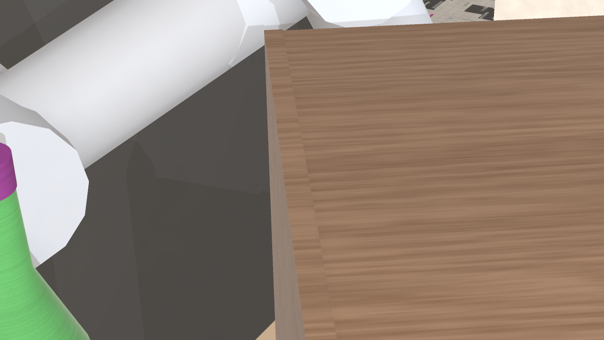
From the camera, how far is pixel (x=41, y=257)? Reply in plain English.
That's 0.588 metres.
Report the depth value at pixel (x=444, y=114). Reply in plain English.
Looks like 0.471 metres.
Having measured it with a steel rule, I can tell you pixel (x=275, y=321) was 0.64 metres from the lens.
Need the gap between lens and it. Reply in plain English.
It's 0.64 metres, as stated.
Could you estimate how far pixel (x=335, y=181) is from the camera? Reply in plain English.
0.423 metres from the camera.
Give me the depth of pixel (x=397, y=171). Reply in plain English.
0.43 metres from the camera.
